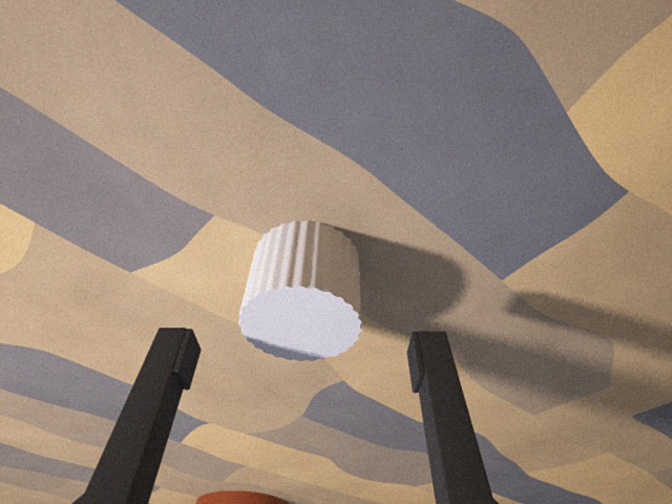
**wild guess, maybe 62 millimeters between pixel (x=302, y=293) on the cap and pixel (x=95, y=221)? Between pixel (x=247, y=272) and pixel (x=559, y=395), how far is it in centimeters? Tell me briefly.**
Approximately 18.9 centimeters.

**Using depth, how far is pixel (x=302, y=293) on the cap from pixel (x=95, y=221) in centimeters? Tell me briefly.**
Close to 8.3 centimeters.

